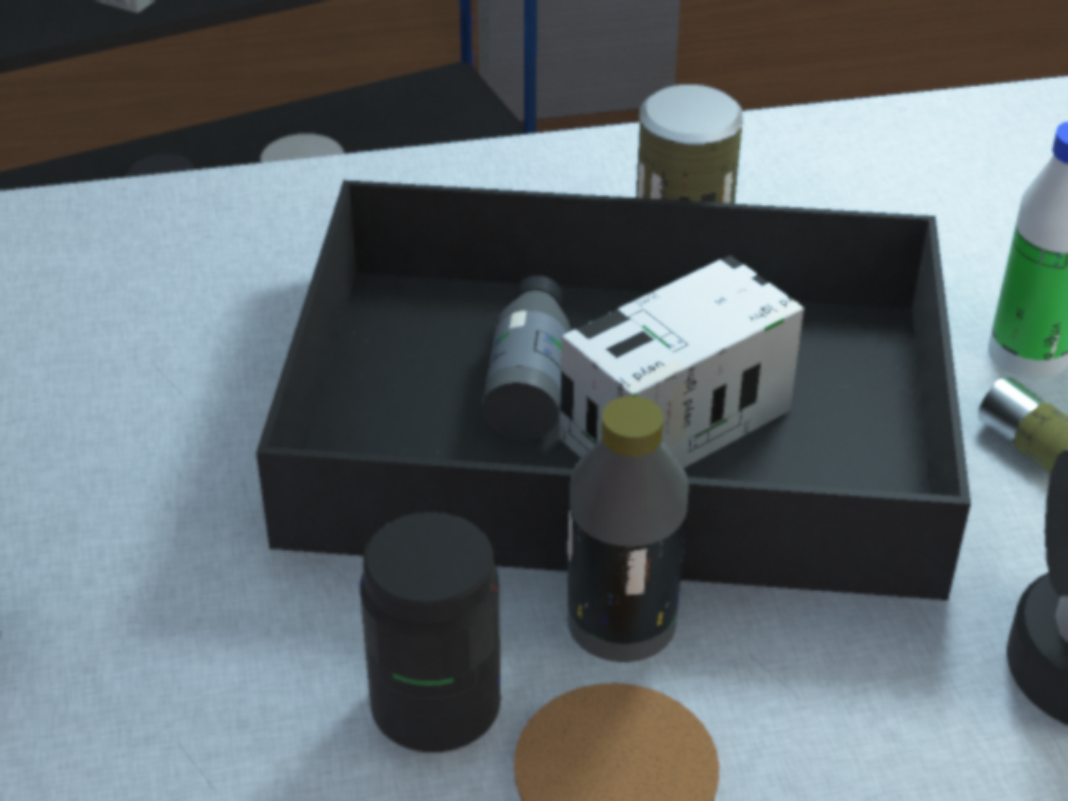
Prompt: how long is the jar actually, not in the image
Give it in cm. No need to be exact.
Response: The true length of the jar, not its pixel size, is 12 cm.

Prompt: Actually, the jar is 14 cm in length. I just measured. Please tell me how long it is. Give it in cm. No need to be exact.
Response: The span of the jar along its longest direction is 14 cm.

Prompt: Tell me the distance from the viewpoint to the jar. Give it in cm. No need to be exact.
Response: The camera is separated from the jar by 94 cm.

